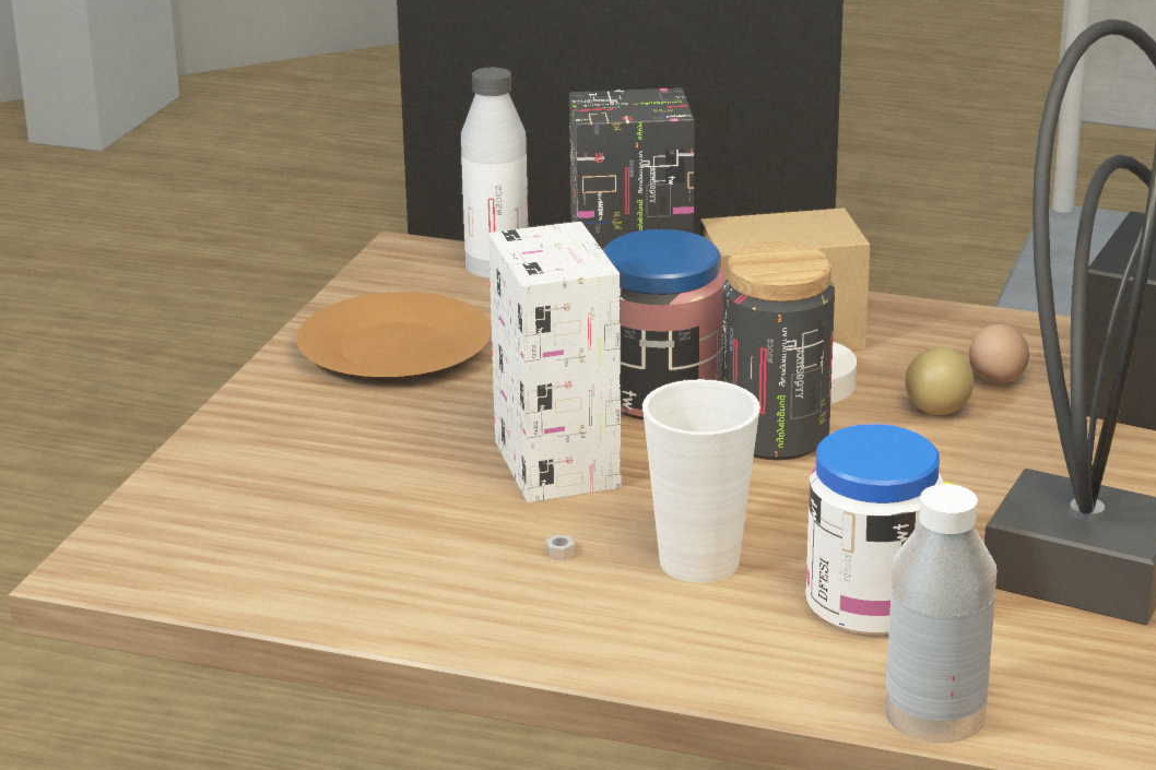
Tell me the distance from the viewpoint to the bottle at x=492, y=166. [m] 1.76 meters.
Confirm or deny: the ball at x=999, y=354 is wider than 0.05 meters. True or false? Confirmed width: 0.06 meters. True.
